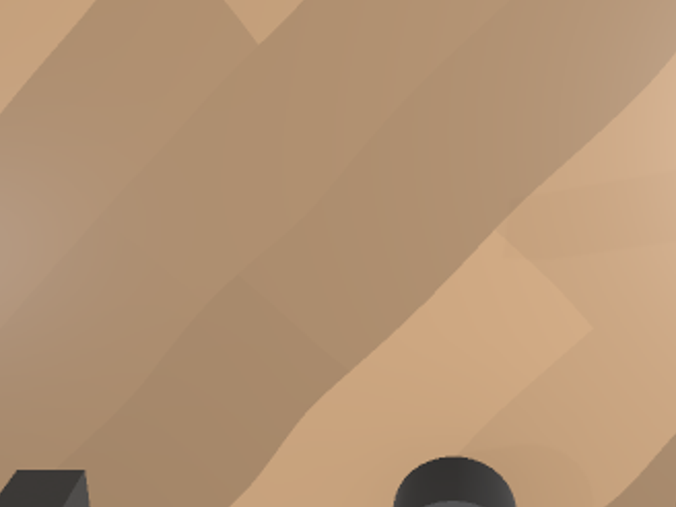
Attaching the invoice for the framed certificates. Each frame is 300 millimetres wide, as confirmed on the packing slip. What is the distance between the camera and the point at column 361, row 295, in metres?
0.242 m

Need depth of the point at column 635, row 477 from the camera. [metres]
0.244 m

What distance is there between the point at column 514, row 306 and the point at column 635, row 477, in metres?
0.064 m

